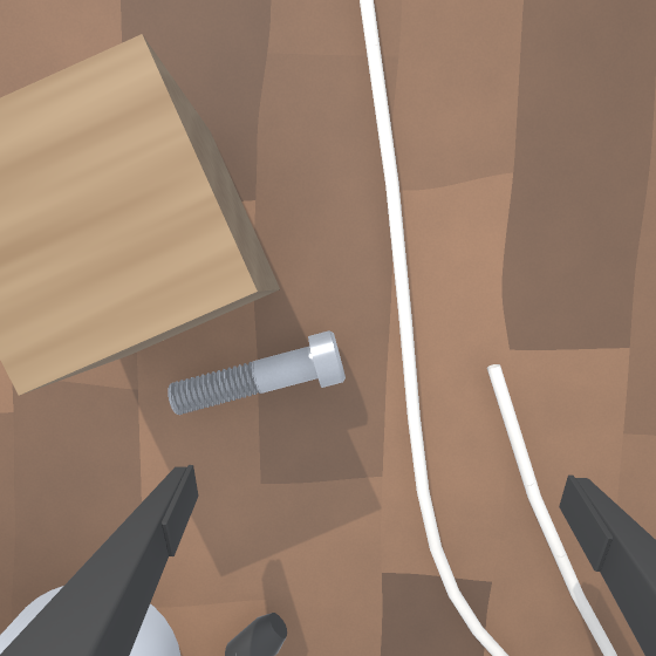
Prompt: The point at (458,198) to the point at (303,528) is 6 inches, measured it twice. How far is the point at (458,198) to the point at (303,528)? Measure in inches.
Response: Straight line: 6 inches.

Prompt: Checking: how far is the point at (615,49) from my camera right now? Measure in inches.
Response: The camera is 7 inches from the point at (615,49).

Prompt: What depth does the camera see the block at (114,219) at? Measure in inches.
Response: 4 inches.

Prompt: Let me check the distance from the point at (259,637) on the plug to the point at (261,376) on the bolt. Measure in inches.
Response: 4 inches

